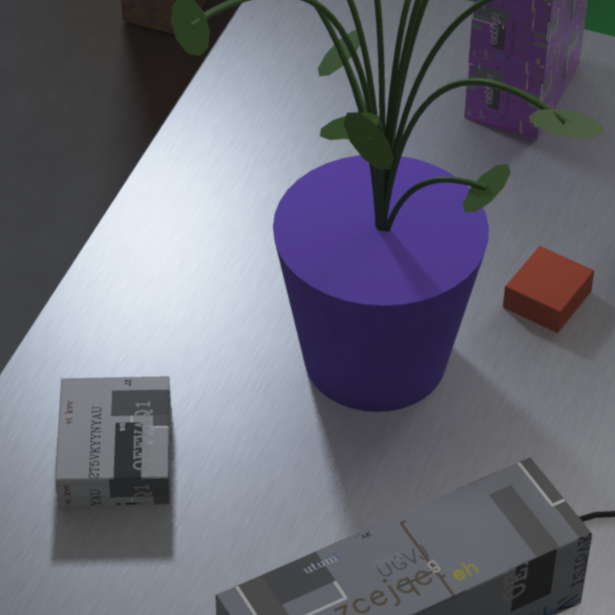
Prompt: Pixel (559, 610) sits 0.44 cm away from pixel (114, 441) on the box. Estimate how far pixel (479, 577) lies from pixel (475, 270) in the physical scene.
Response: Approx. 21 cm.

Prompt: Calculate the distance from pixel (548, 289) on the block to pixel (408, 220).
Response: Approx. 15 cm.

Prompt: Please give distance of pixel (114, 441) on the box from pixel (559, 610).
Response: It looks closer to 30 cm, so I'd double-check that 0.44 cm.

